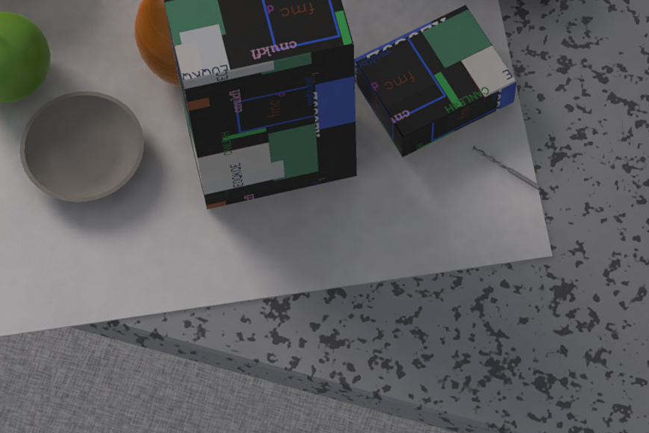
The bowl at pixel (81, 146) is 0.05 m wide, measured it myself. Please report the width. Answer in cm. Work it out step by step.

Real size: about 5.0 cm (given)
So the width is 5.0 cm.
